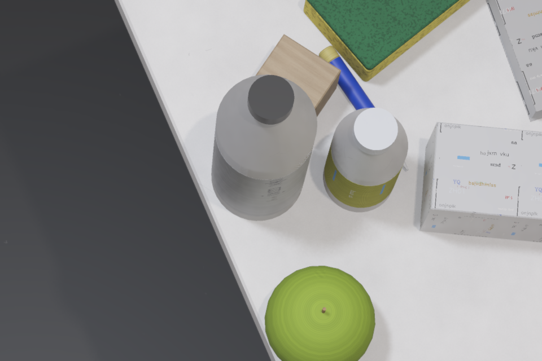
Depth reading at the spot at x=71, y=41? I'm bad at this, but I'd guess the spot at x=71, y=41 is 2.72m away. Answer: 2.6m from the camera.
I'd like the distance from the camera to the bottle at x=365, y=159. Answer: It's 1.58m away.
